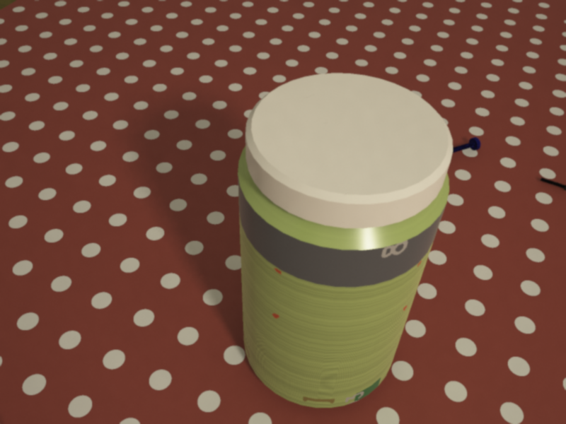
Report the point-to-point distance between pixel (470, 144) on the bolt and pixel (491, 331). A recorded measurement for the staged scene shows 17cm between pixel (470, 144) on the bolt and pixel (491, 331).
17cm
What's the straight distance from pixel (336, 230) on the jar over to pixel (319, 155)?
3cm
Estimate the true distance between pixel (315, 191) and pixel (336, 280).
4cm
